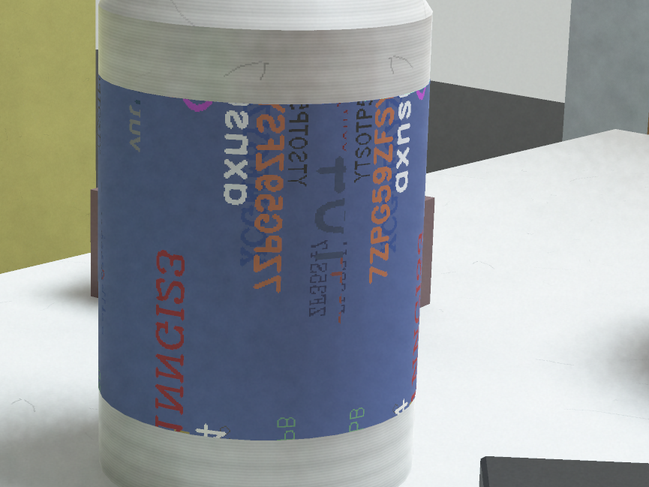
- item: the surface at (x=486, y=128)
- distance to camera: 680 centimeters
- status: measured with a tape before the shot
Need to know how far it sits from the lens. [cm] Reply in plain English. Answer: It's 680 cm away.
